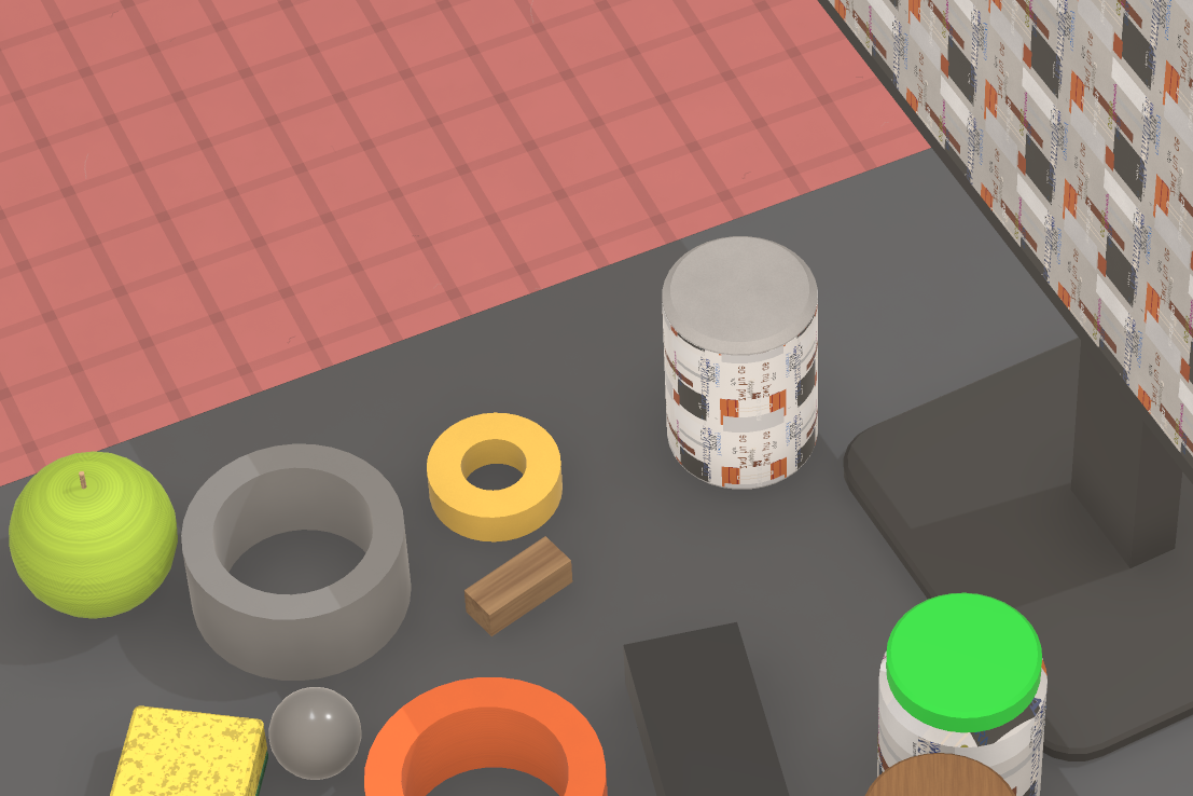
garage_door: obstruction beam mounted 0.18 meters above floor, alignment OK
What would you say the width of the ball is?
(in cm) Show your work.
Distance: about 214.6 cm
Edges: (268, 733), (360, 733)
Size in pixels = 360 - 268 = 92 px
Focal length: about 4660 px
Real size = distance * size in pixels / focal length = 214.6 * 92 / 4660 = 4.2 cm
